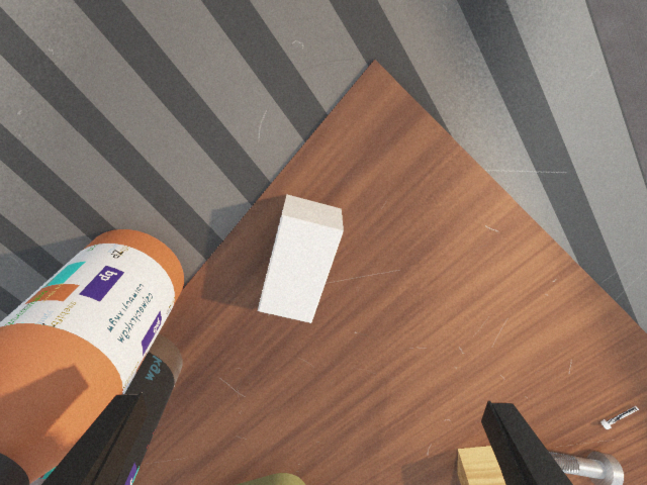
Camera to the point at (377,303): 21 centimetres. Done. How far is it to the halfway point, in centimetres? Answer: 10.5 cm.
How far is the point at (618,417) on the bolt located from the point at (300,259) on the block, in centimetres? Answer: 24.5 cm.
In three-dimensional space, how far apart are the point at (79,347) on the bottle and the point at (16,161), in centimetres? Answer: 10.4 cm.
